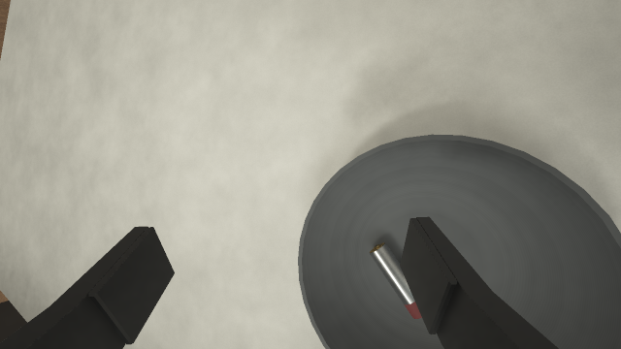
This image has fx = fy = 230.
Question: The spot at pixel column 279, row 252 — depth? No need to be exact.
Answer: It's roughly 21 cm from the lens.

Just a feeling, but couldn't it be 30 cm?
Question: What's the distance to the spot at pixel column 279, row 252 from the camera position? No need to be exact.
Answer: Looks like 21 cm.

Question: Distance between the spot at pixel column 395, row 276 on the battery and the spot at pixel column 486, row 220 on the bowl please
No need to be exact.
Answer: Roughly 7 cm.

